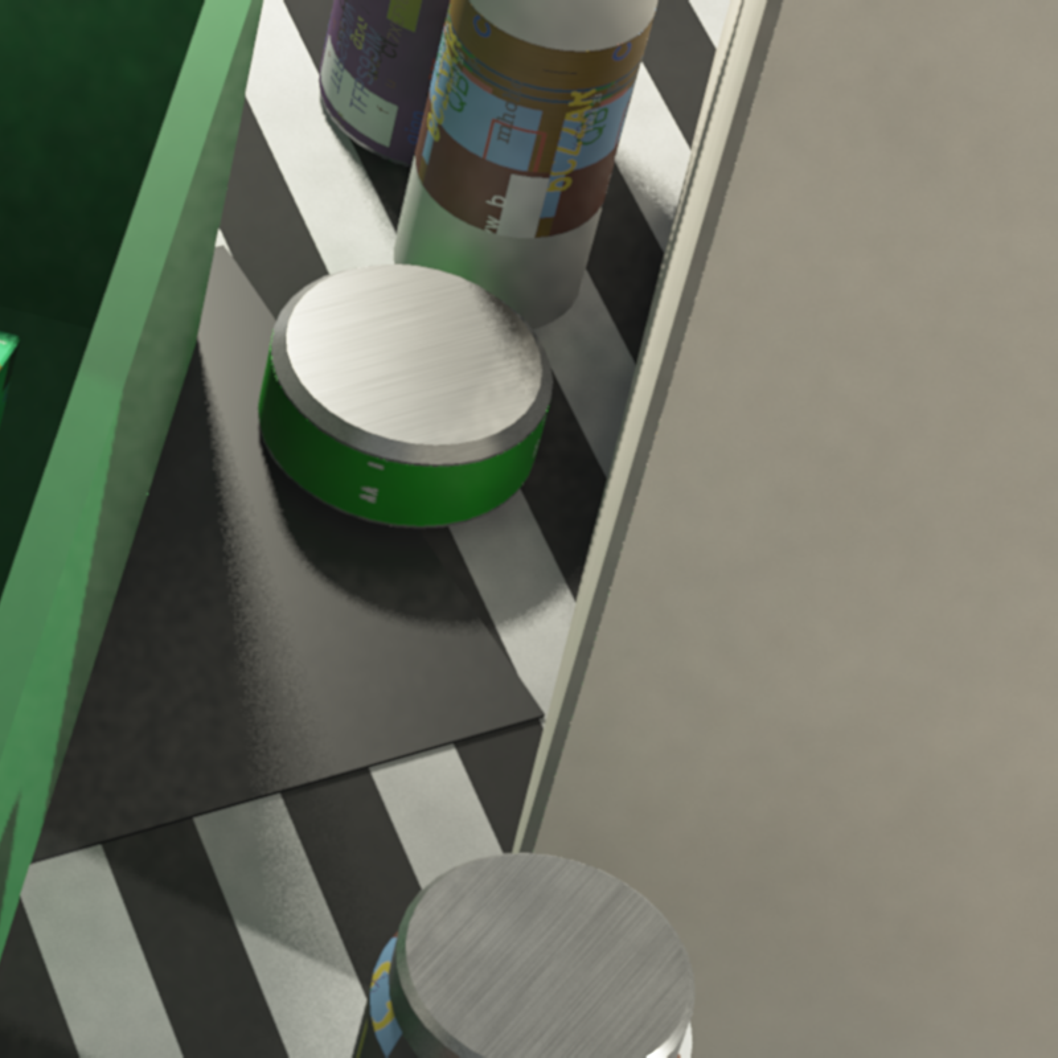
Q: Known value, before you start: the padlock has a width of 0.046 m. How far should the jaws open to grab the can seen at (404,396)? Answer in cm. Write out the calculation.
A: Distance from the camera ≈ 146.6 cm
Edge pixels: (266, 366), (543, 425)
Apparent size = √((543 − 266)² + (425 − 366)²) = 283 px
Focal length ≈ 4960 px
Actual size = distance from the camera × apparent size ÷ focal length = 146.6 × 283 ÷ 4960 = 8.4 cm
